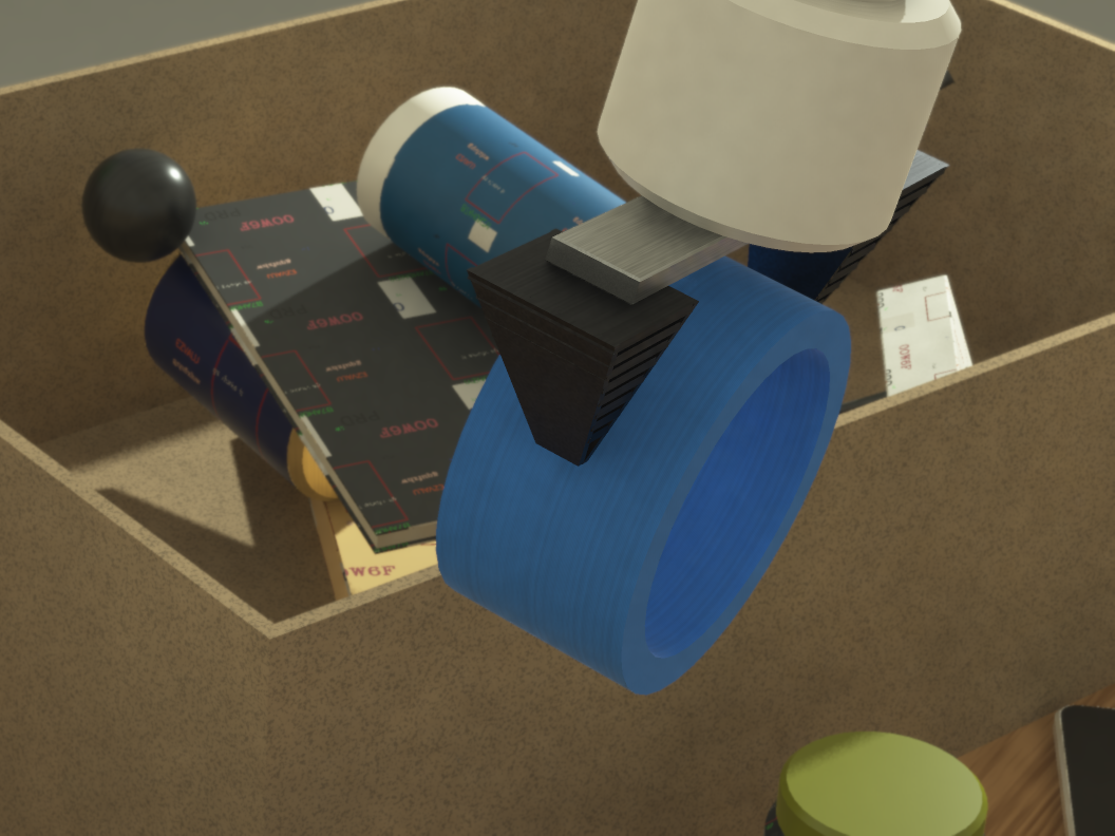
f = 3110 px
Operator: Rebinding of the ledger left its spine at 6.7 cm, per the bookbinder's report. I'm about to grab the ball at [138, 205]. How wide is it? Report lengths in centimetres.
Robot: 4.6 cm
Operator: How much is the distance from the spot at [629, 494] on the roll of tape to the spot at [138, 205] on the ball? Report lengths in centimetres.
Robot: 62.8 cm
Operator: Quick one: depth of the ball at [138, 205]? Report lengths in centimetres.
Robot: 124.1 cm
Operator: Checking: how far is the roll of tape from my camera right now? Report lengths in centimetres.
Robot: 64 cm
